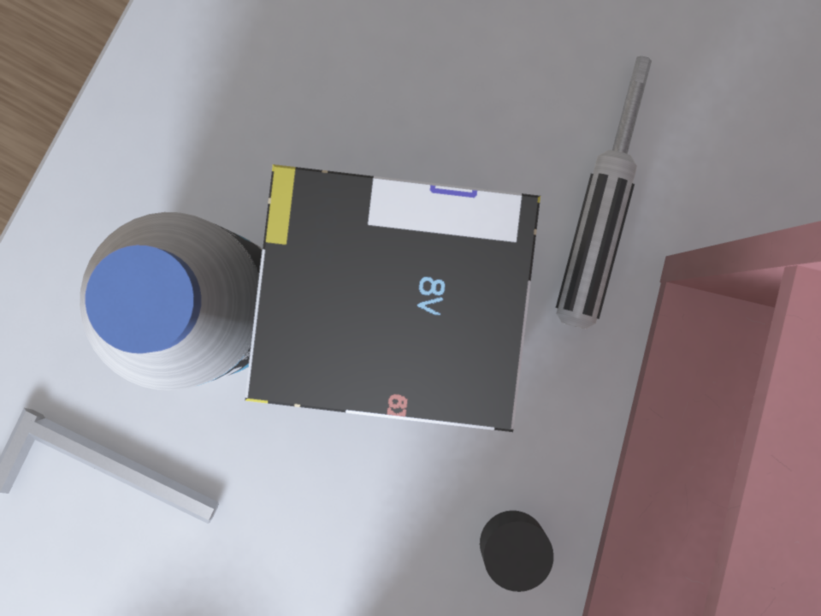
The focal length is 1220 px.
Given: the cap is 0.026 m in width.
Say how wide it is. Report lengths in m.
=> 0.026 m
